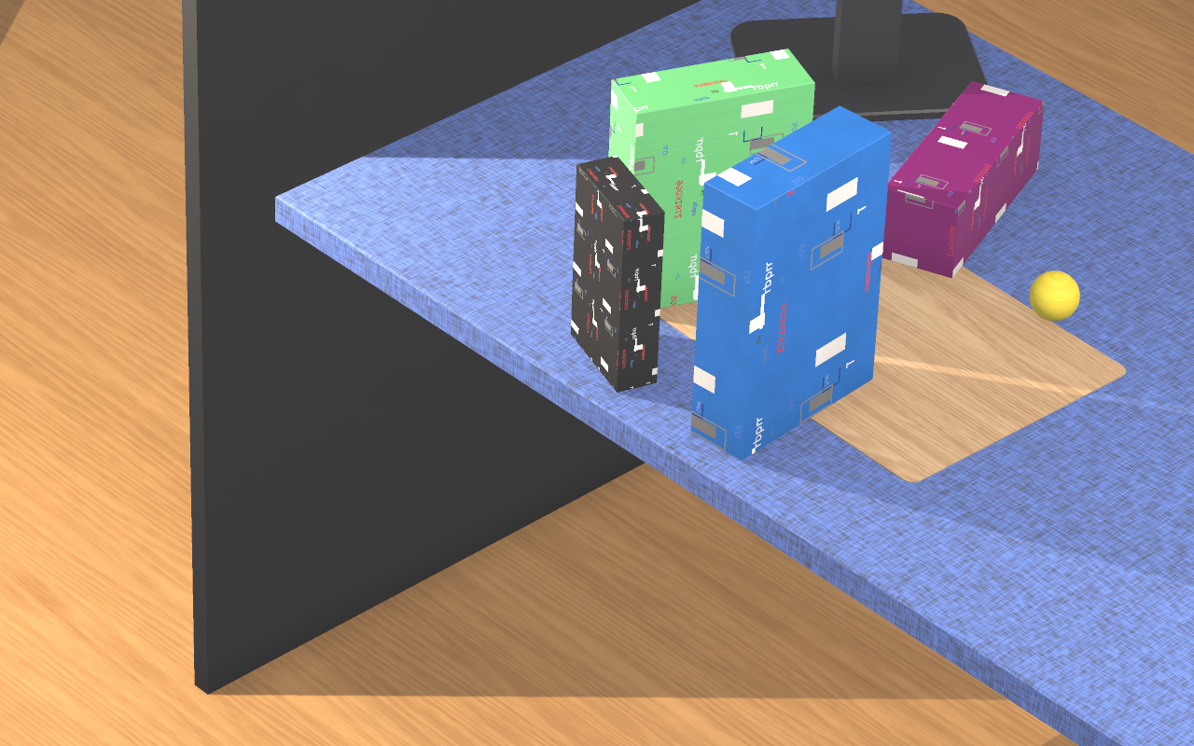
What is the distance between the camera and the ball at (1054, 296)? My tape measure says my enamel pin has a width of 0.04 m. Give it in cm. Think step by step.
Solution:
Actual span ~ 4.2 cm
Endpoints: (1032, 307), (1077, 284)
Span in pixels = sqrt((1077 - 1032)**2 + (307 - 284)**2) = 51 px
Focal length ~ 4980 px
Depth = focal length * actual span / span in pixels = 4980 * 4.2 / 51 = 410.1 cm
